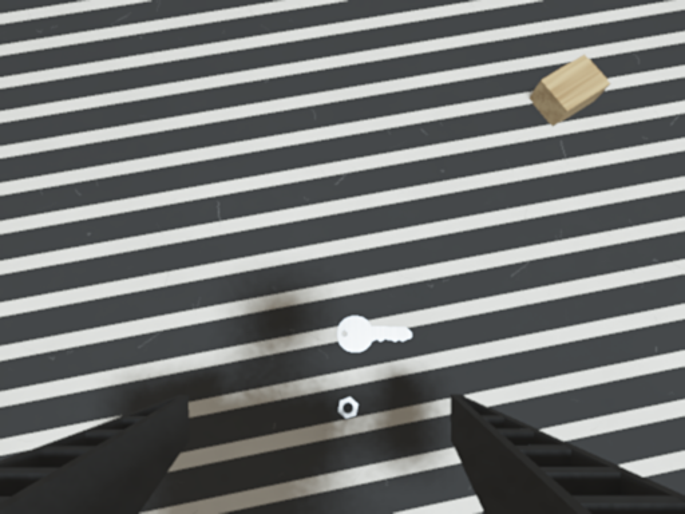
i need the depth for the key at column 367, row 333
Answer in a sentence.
The camera is separated from the key at column 367, row 333 by 9.9 inches.
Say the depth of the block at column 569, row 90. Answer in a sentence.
The distance between the lens and the block at column 569, row 90 is 10.7 inches.
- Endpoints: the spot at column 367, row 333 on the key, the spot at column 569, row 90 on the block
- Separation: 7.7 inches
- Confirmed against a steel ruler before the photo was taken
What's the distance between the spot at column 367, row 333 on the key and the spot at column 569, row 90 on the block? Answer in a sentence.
From the spot at column 367, row 333 on the key to the spot at column 569, row 90 on the block it is 7.7 inches.
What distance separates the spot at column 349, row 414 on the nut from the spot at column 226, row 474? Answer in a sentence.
Measured in 3D, the distance from the spot at column 349, row 414 on the nut to the spot at column 226, row 474 is 2.9 inches.
